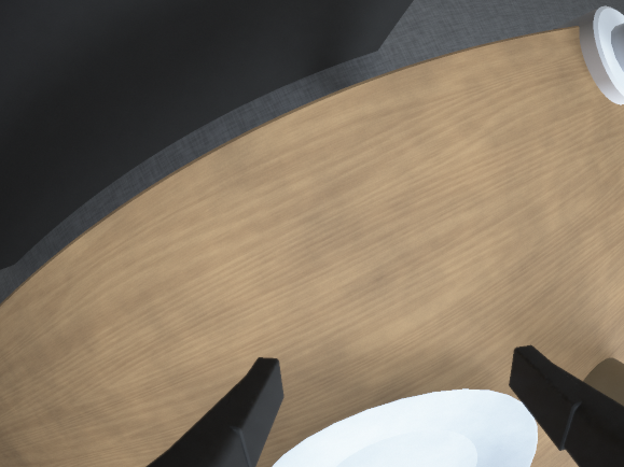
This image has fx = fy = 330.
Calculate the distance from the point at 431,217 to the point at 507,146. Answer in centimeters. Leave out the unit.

7.1

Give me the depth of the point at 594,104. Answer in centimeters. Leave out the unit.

17.1

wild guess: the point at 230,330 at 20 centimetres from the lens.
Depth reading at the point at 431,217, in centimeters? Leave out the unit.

17.9

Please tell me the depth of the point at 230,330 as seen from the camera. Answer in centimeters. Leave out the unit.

18.3

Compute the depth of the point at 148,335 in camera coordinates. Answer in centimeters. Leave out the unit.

18.1

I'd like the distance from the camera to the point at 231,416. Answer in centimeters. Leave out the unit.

7.2

